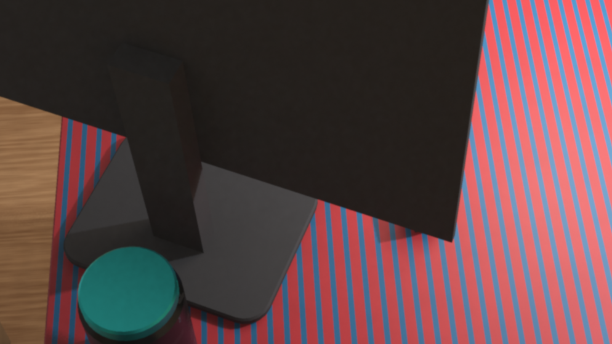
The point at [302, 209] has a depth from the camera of 1180 mm.
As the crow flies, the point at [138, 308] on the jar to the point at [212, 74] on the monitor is 201 mm.
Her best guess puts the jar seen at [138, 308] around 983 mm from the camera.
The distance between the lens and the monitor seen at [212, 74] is 945 mm.
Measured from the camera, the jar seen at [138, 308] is 968 mm away.
